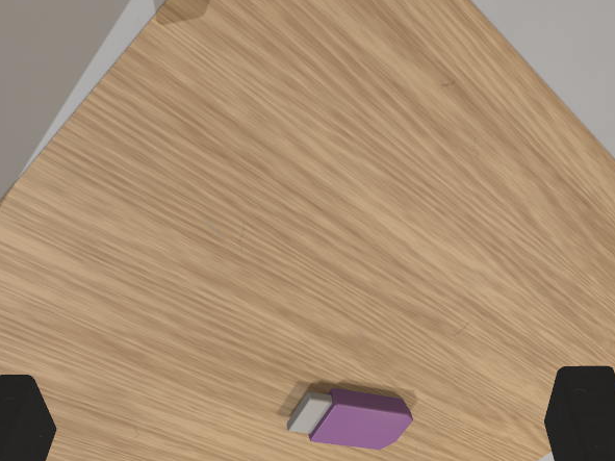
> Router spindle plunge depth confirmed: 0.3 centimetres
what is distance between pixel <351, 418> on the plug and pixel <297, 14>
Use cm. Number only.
16.5
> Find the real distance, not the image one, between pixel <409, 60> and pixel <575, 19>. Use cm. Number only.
4.9
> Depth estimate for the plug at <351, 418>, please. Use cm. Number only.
28.5
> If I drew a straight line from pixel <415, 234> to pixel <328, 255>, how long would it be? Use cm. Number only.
3
